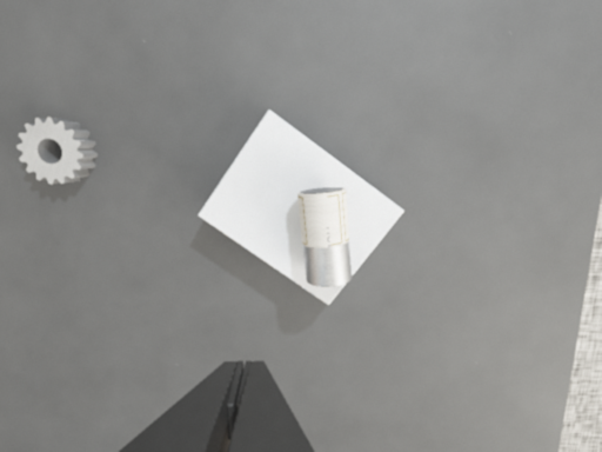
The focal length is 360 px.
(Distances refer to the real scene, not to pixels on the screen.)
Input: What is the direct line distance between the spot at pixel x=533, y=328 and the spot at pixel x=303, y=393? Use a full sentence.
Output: A string stretched from the spot at pixel x=533, y=328 to the spot at pixel x=303, y=393 would measure 17.1 cm.
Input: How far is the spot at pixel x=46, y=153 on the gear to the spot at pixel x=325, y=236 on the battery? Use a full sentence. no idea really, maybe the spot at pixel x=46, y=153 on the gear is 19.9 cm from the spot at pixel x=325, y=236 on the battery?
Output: The direct distance between the spot at pixel x=46, y=153 on the gear and the spot at pixel x=325, y=236 on the battery works out to 18.1 cm.
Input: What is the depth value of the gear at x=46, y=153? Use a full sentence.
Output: The gear at x=46, y=153 has a depth from the camera of 22.3 cm.
